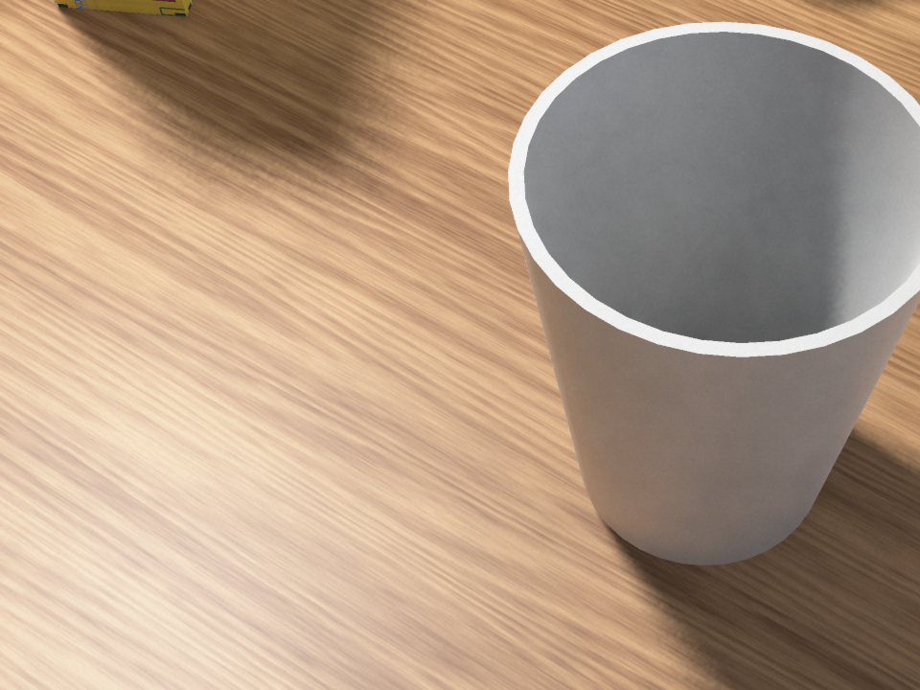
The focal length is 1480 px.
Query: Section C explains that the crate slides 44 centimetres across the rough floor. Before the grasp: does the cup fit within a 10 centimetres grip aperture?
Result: Yes.
